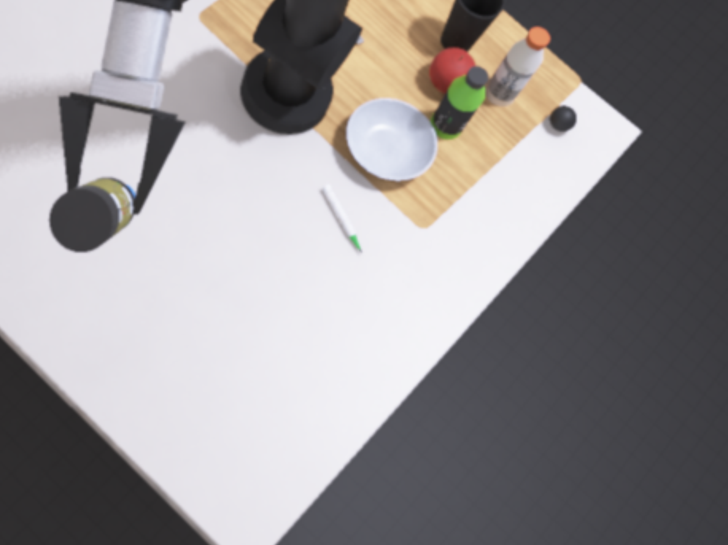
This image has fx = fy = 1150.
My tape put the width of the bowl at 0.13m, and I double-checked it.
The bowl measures 0.13m across.
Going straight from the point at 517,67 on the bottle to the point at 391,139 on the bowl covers 0.21m.
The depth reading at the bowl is 1.71m.
